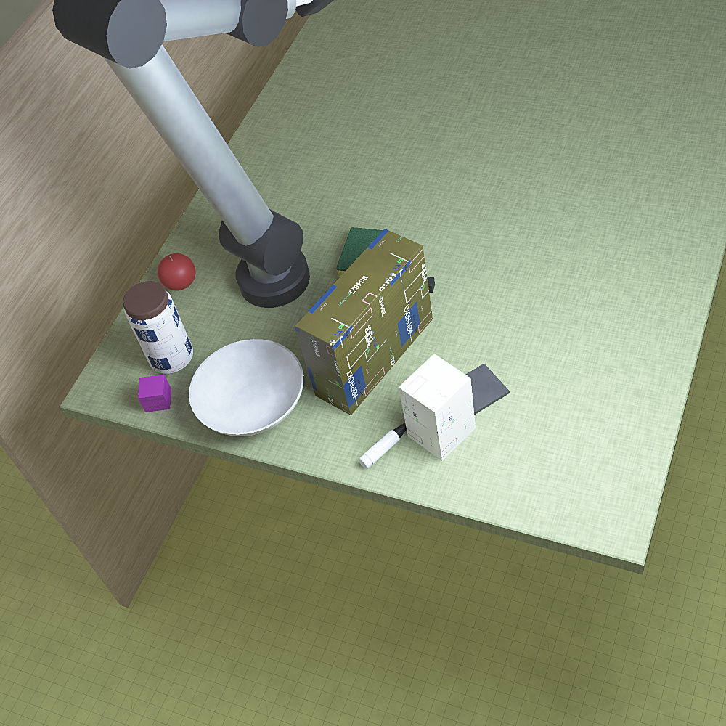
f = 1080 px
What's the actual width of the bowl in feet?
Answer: ~0.5 ft
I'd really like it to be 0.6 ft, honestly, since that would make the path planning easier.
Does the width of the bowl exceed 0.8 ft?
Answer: no
